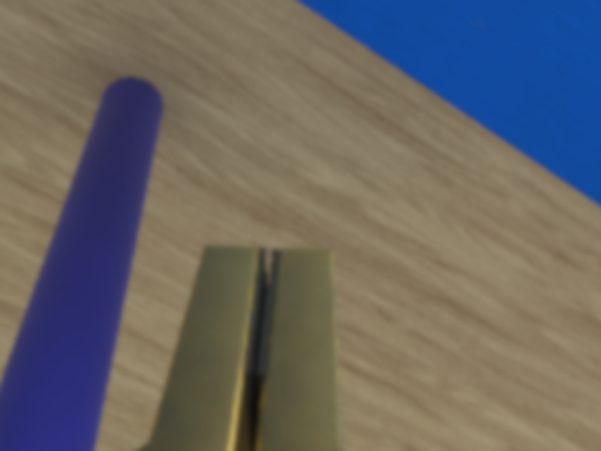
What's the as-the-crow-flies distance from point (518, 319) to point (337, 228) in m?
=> 0.375m
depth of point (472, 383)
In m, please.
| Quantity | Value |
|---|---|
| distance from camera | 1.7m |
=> 1.7m
